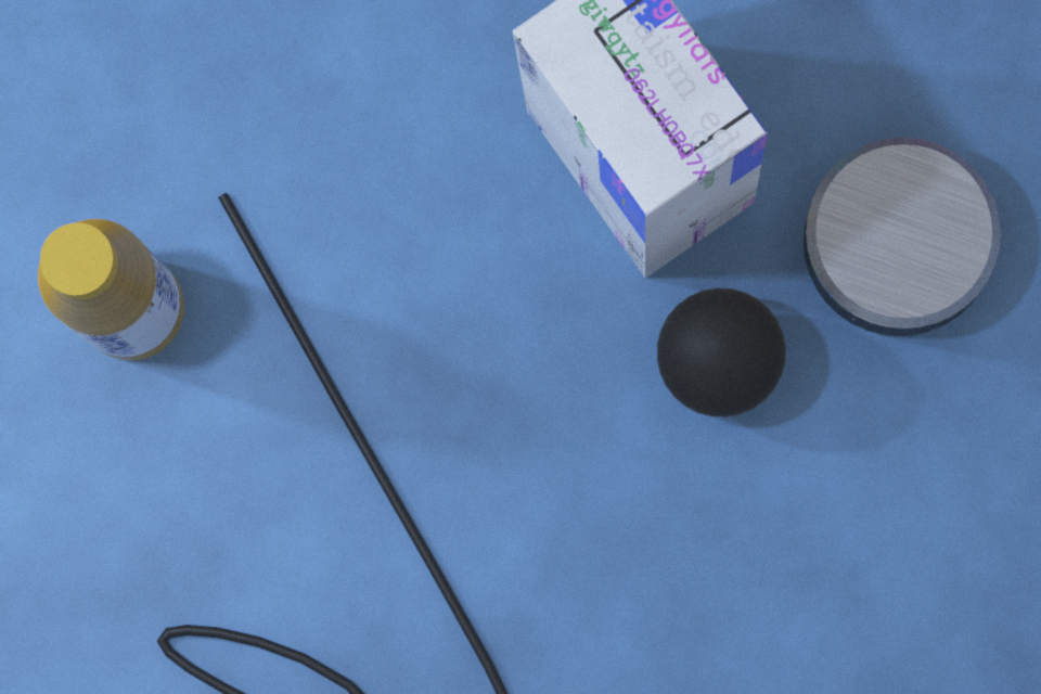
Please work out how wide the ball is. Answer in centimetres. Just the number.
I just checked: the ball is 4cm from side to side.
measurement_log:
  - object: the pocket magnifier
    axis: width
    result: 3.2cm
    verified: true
4
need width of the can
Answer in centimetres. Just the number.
6
